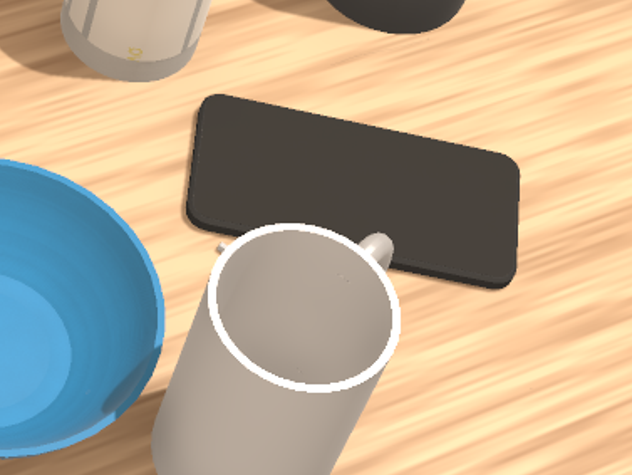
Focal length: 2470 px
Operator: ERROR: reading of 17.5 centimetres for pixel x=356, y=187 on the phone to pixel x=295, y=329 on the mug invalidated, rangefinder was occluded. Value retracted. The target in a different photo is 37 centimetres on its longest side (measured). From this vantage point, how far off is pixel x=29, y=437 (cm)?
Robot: approximately 93.8 centimetres
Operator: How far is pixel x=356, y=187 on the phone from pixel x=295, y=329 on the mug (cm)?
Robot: approximately 11.2 centimetres
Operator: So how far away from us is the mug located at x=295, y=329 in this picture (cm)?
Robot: approximately 95.4 centimetres
